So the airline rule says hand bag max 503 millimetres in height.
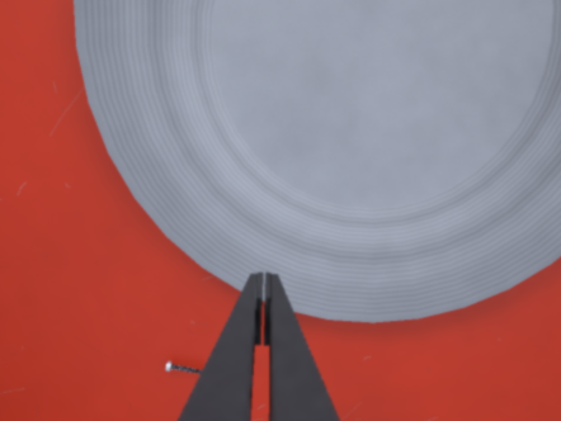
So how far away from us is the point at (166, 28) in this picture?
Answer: 199 millimetres
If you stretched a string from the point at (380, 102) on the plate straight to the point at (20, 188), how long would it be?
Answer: 179 millimetres
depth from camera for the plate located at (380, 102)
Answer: 211 millimetres
